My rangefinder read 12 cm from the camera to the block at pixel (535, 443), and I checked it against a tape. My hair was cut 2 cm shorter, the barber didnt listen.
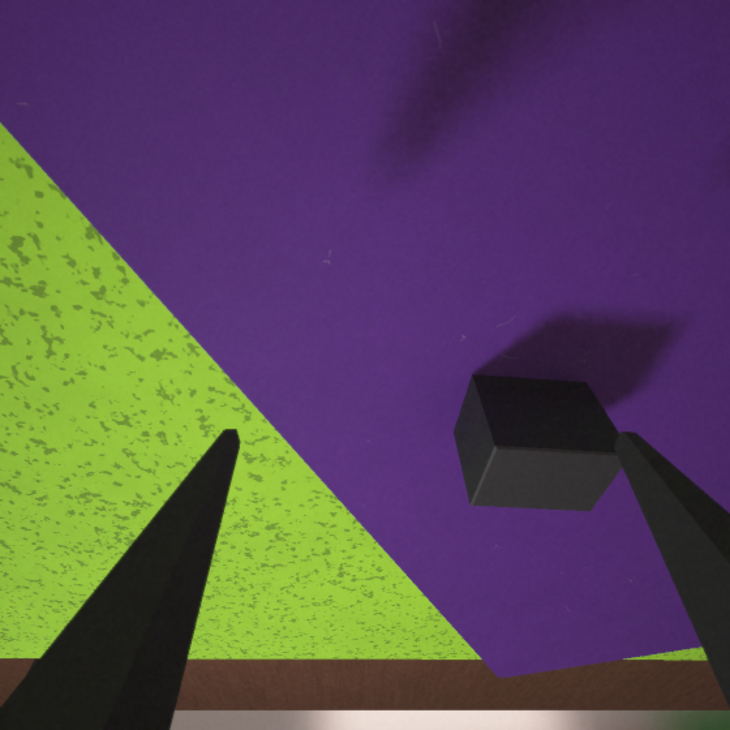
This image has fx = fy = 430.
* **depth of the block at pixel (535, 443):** 12 cm
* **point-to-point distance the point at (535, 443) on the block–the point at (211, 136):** 11 cm
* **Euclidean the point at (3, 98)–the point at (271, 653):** 34 cm
